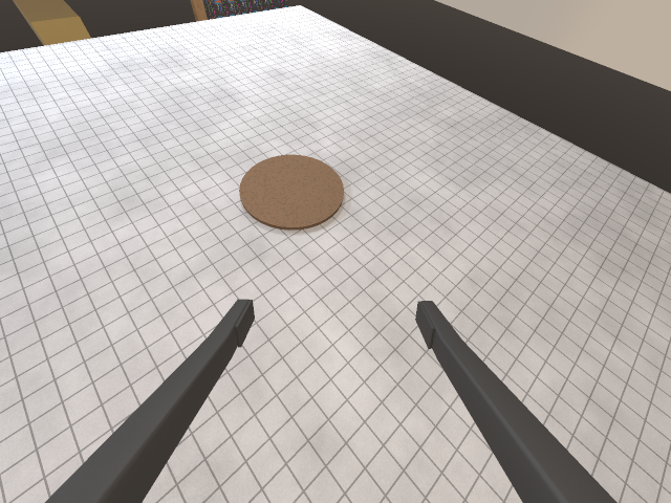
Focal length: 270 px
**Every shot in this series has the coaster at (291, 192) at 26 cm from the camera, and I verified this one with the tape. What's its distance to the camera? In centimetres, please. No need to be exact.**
26 cm

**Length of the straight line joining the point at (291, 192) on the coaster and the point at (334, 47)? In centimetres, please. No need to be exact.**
approximately 37 cm

